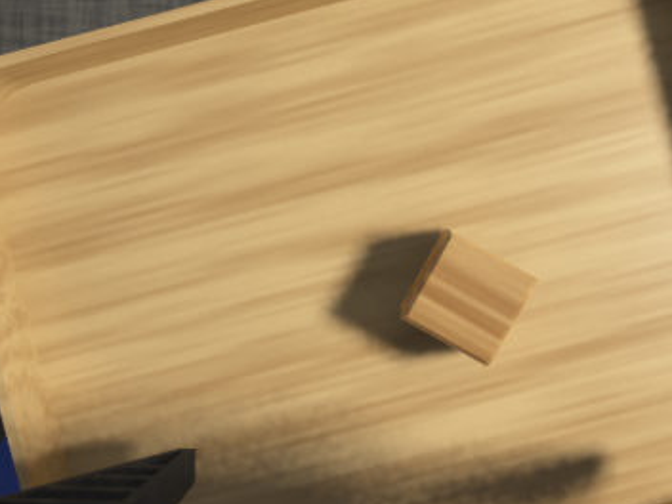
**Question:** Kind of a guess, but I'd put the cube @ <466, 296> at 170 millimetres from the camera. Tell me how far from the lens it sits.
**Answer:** 146 millimetres

